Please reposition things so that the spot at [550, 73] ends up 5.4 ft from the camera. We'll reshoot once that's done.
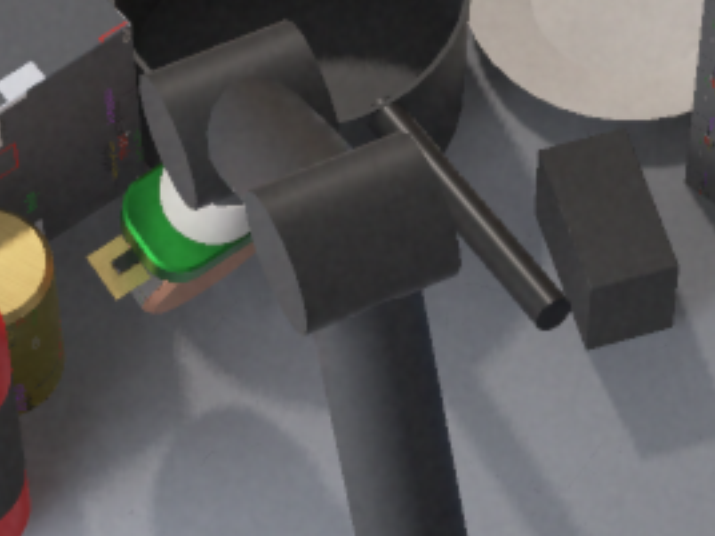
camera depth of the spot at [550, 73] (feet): 8.8
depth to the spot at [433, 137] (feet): 8.7
